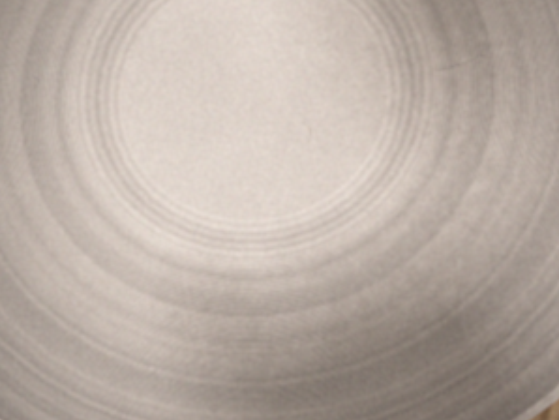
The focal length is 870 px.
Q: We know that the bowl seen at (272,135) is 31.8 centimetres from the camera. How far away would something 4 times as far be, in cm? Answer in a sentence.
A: That comes to 127.2 centimetres.
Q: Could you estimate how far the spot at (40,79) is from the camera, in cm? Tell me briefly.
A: Depth: 28.4 centimetres.
